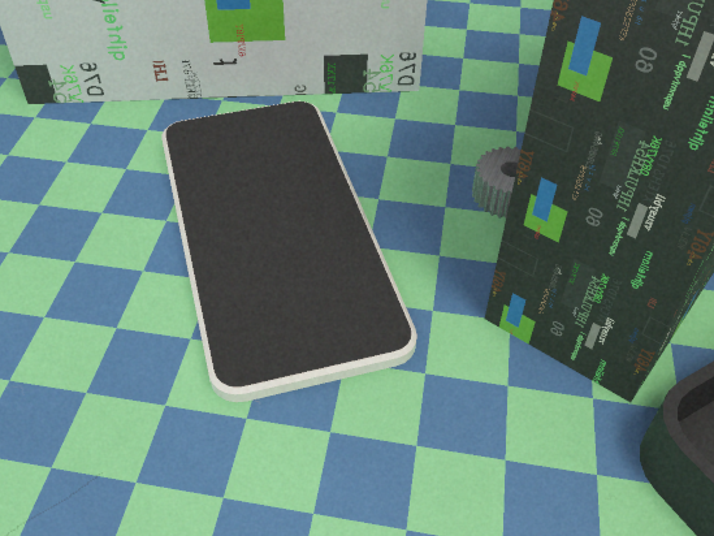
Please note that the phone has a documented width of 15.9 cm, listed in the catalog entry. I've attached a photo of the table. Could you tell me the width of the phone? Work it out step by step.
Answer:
Real size = 15.9 cm, as given
Answer: 15.9 cm
